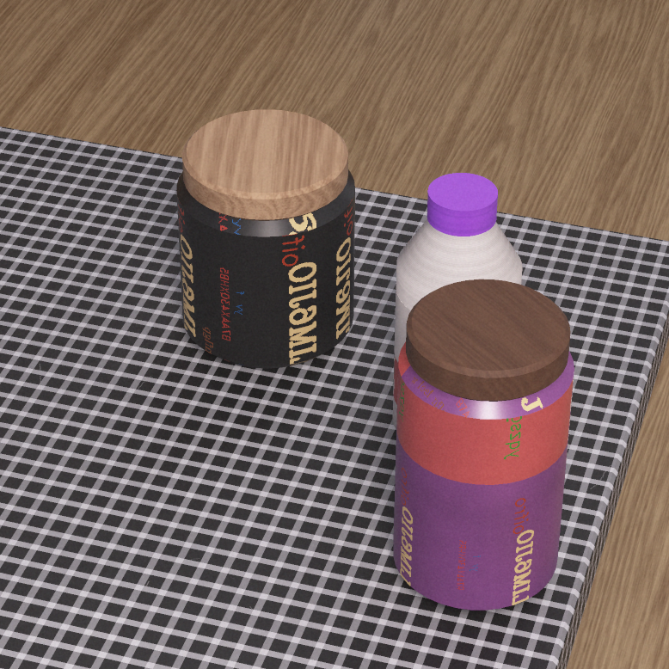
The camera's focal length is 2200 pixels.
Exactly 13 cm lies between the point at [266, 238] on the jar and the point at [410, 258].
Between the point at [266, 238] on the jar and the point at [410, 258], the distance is 13 cm.
